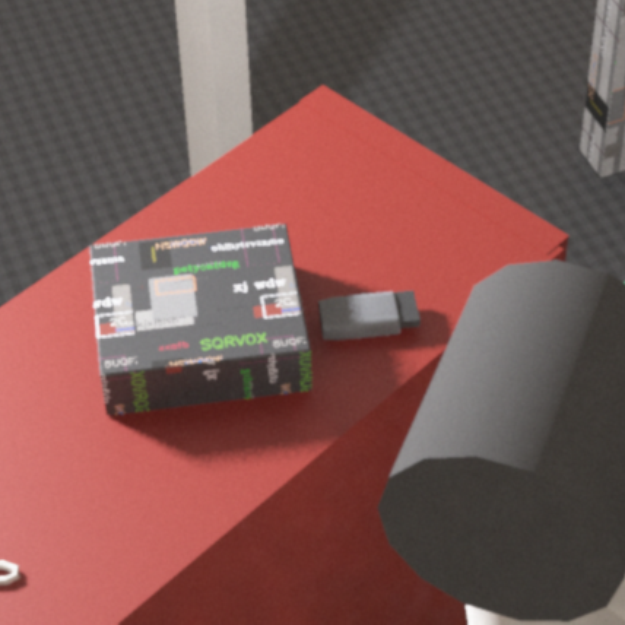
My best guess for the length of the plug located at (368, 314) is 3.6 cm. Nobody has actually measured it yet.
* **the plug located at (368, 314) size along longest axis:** 4.3 cm.
